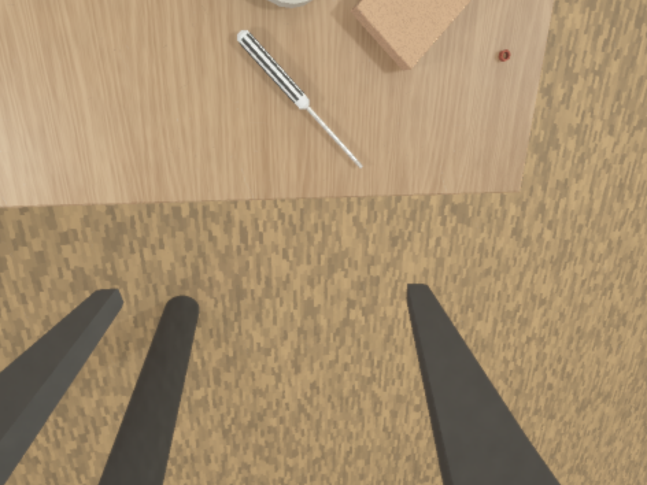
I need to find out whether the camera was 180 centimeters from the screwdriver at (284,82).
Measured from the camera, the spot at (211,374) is 119 centimeters away.
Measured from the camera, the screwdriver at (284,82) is 33 centimeters away.
